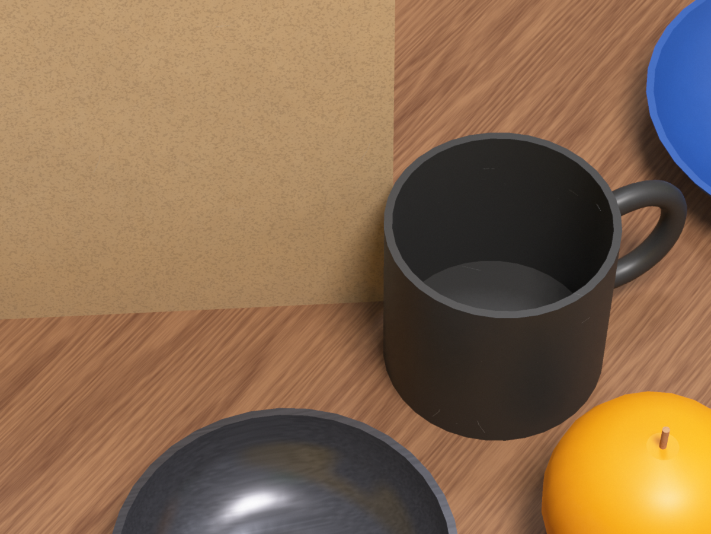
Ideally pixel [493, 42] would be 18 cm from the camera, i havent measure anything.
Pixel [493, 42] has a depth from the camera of 92.3 cm.
